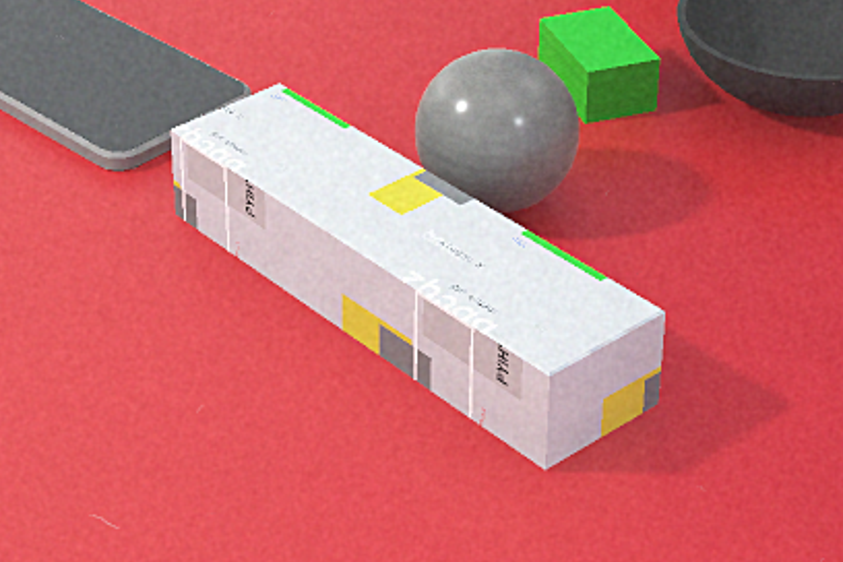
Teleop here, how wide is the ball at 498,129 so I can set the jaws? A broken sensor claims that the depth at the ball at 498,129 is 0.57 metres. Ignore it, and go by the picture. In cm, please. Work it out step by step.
Distance ≈ 75.5 cm
Edges: (431, 84), (571, 168)
Size in pixels = √((571 - 431)² + (168 - 84)²) = 163 px
Focal length ≈ 2230 px
Actual size = distance × size in pixels / focal length = 75.5 × 163 / 2230 = 5.5 cm
